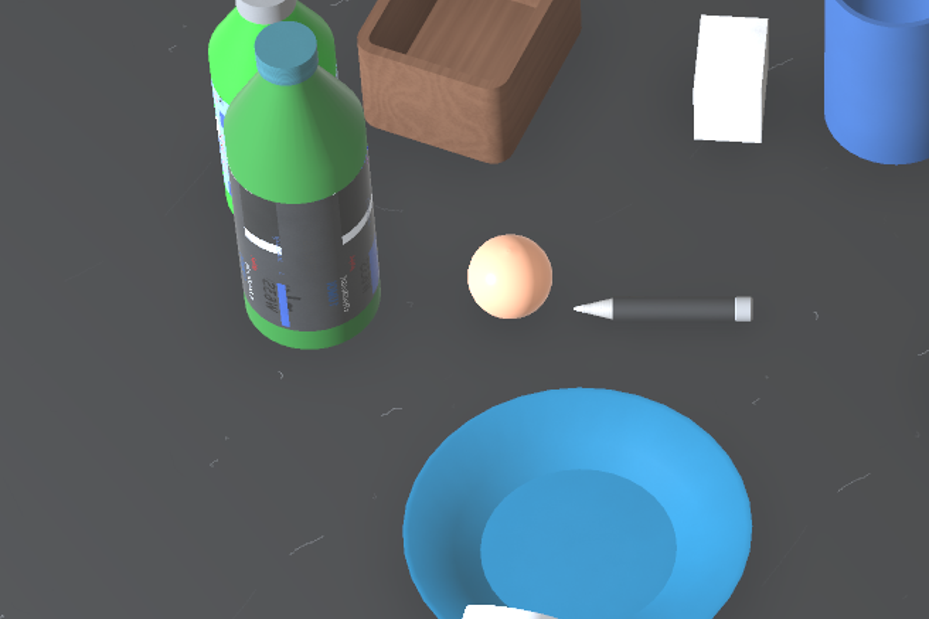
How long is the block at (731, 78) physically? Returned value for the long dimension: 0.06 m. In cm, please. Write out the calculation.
Physical span ≈ 6.0 cm (given)
Answer: 6.0 cm
